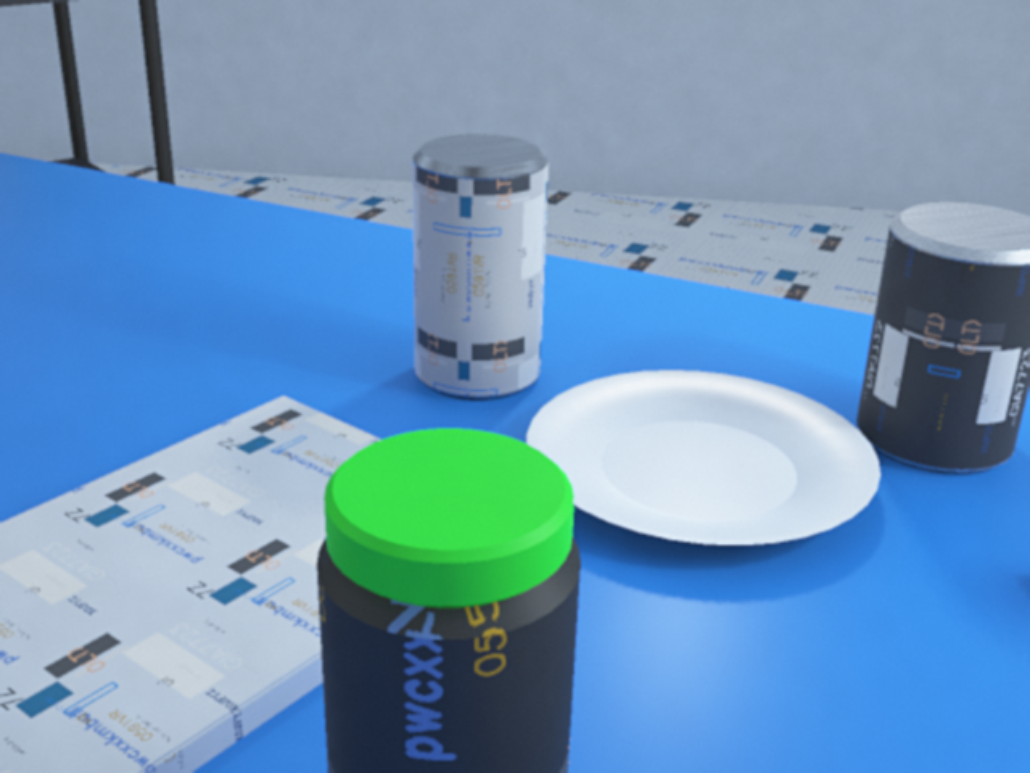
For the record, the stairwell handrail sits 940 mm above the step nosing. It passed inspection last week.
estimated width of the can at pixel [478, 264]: 63 mm
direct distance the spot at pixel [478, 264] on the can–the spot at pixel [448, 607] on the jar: 339 mm
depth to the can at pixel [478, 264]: 587 mm
